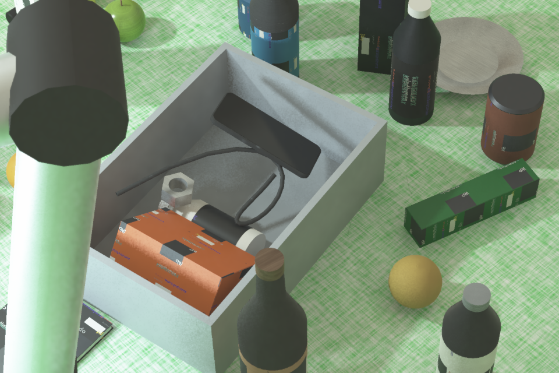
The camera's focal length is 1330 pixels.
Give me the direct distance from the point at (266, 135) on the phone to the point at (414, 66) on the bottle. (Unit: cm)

roughly 22.4 cm

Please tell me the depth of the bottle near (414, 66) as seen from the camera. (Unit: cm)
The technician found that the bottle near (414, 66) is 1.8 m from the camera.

180 cm

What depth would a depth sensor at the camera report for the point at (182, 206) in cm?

roughly 173.1 cm

